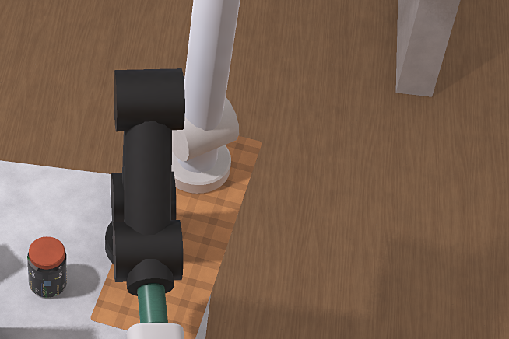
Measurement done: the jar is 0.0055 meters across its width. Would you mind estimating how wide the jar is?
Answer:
That 0.0055 meters doesn't fit this picture. I'd estimate 0.07 meters.
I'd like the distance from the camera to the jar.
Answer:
Somewhere near 2.56 meters.
